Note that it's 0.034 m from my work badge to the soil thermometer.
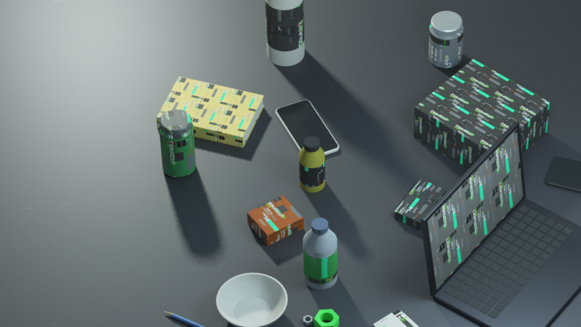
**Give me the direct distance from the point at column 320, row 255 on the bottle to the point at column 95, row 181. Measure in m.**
0.52 m

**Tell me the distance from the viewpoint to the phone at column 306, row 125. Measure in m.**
It's about 4.15 m away.

